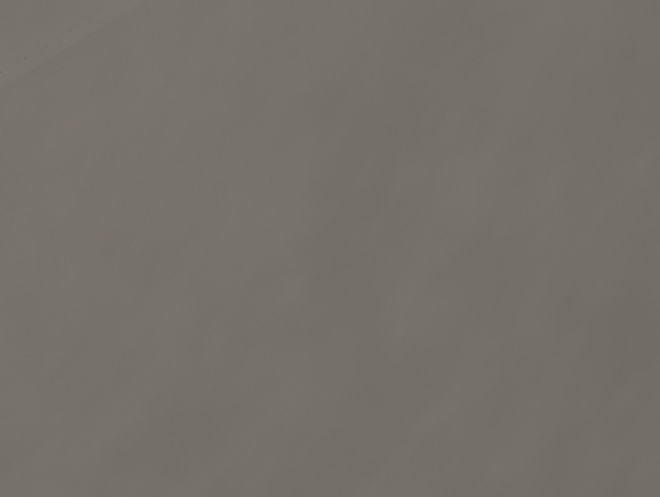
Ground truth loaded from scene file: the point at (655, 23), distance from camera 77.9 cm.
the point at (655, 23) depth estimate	77.9 cm
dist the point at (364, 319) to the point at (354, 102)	7.3 cm
